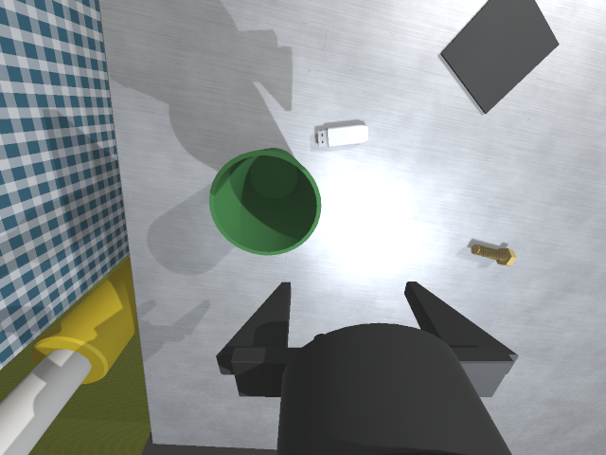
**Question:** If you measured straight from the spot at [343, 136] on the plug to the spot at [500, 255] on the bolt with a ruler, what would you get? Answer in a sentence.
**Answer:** The vector from the spot at [343, 136] on the plug to the spot at [500, 255] on the bolt has a length of 23 centimeters.

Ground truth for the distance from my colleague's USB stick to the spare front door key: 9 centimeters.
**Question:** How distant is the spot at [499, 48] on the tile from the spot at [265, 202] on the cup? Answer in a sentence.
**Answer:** Taking depth into account, the spot at [265, 202] on the cup and the spot at [499, 48] on the tile are 24 centimeters apart.

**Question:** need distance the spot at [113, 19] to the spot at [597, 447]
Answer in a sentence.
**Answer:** Measured in 3D, the distance from the spot at [113, 19] to the spot at [597, 447] is 102 centimeters.

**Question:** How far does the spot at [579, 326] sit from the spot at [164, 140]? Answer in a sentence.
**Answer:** Taking depth into account, the spot at [164, 140] and the spot at [579, 326] are 59 centimeters apart.

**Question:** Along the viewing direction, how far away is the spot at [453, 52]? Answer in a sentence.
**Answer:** The z-distance from the camera to the spot at [453, 52] is 21 centimeters.

